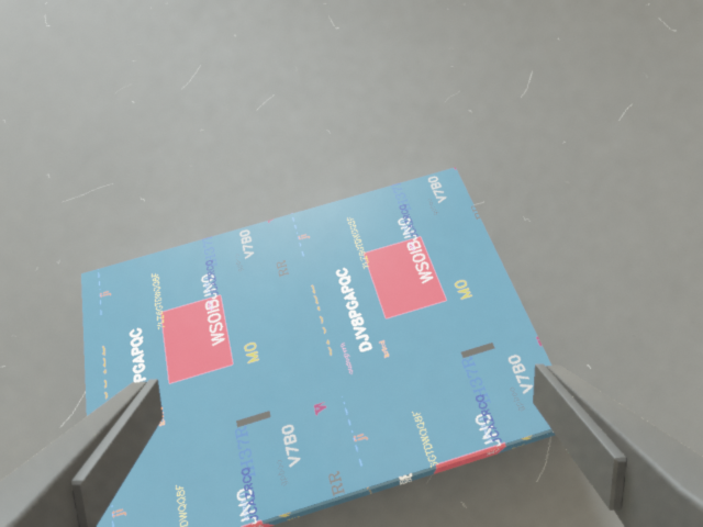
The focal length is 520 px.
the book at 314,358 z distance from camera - 9 in
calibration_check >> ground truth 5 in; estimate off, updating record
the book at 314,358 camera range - 5 in
